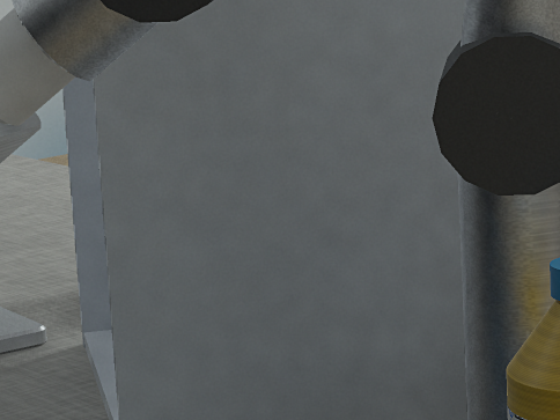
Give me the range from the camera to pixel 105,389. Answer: Roughly 116.4 cm.
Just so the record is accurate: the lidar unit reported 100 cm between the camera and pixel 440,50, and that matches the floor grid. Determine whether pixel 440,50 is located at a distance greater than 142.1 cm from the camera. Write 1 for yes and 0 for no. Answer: 0
